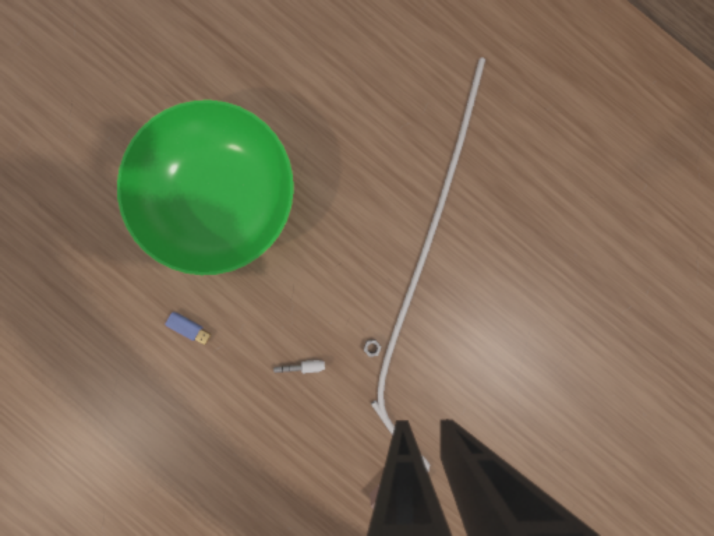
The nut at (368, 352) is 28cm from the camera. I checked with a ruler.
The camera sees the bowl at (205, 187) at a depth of 29cm.
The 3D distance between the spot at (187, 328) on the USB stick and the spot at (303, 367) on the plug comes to 10cm.
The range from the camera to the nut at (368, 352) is 28cm.
